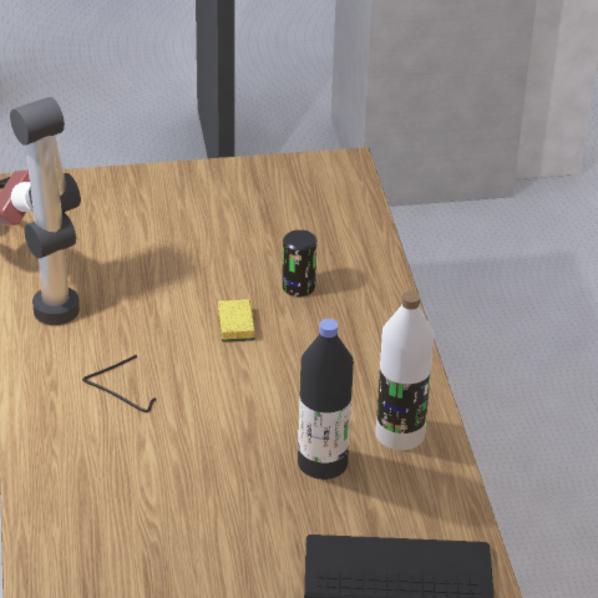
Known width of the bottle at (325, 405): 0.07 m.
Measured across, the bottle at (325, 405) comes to 0.07 m.
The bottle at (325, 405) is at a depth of 2.41 m.
